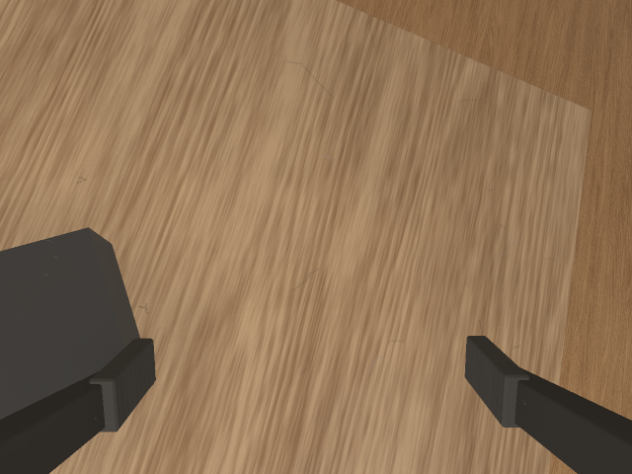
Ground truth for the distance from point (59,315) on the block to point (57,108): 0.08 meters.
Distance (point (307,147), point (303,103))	0.019 meters
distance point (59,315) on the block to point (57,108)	0.08 meters
